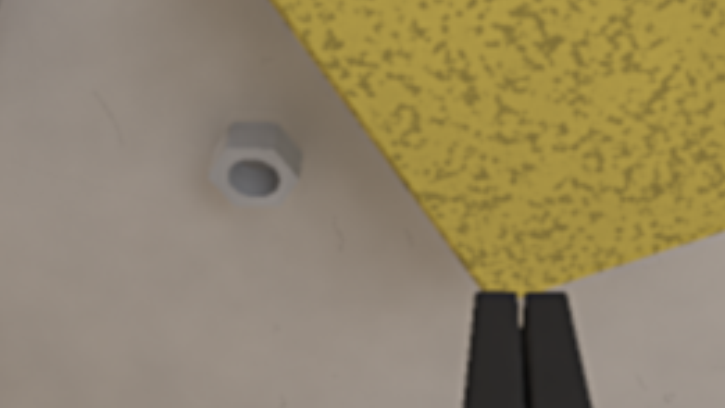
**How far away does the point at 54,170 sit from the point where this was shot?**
Roughly 9.1 inches.

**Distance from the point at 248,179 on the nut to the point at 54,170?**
Roughly 1.6 inches.

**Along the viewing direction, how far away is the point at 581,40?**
Roughly 6.4 inches.

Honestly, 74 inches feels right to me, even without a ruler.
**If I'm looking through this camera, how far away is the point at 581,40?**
Roughly 6.4 inches.

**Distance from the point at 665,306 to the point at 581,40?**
Roughly 4.3 inches.

